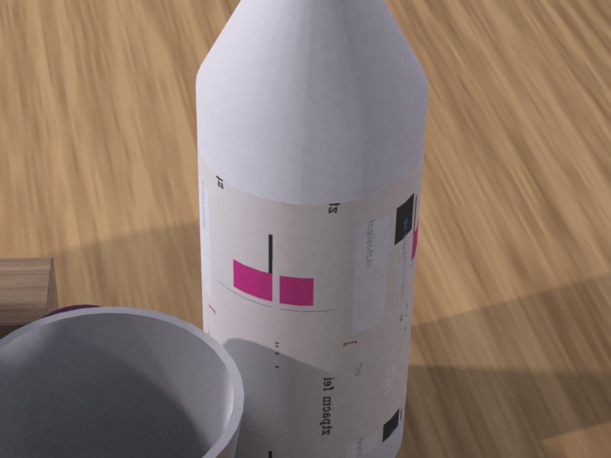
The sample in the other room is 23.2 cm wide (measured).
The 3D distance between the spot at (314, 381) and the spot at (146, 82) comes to 28.2 cm.
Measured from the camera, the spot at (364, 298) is 48.3 cm away.
